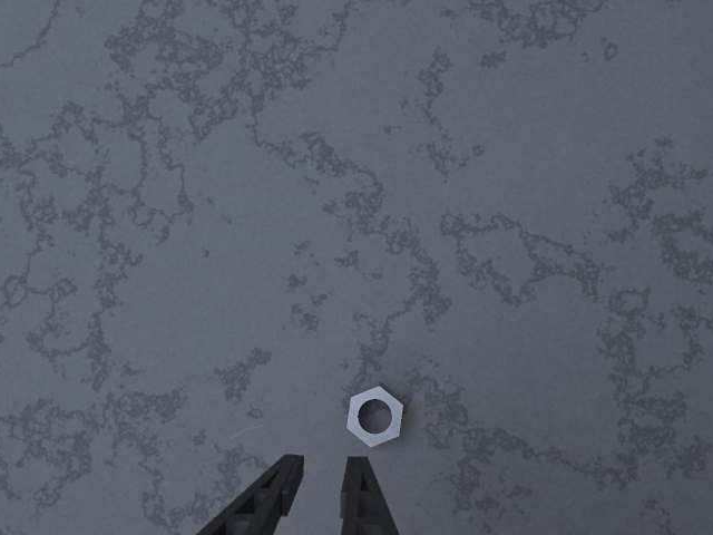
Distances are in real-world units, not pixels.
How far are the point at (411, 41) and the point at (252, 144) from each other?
approximately 102 mm
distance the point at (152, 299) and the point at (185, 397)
approximately 54 mm
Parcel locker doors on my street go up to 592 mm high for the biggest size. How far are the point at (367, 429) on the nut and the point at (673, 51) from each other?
approximately 255 mm
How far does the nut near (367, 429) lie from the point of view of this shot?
approximately 225 mm
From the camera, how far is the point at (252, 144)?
approximately 249 mm
